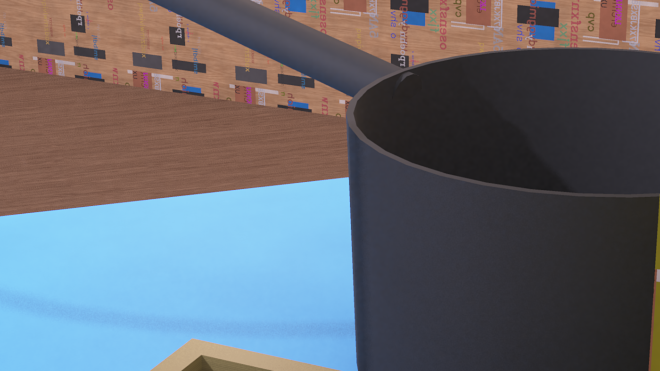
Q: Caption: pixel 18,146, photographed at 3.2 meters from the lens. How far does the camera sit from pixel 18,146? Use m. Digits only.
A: 3.2
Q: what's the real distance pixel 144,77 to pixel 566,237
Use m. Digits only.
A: 3.126
